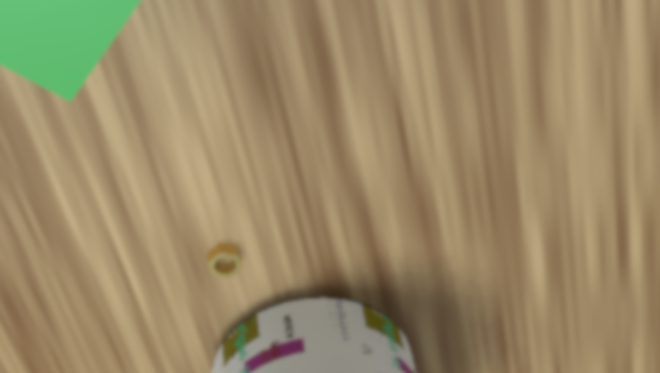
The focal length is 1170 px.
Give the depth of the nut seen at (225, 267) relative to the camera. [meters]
Measured from the camera, the nut seen at (225, 267) is 0.362m away.
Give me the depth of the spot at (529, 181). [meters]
The camera is separated from the spot at (529, 181) by 0.36m.
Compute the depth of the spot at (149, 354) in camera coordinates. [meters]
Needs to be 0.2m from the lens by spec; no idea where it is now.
Seen from the camera, the spot at (149, 354) lies at a depth of 0.383m.
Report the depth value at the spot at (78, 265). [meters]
The spot at (78, 265) is at a depth of 0.357m.
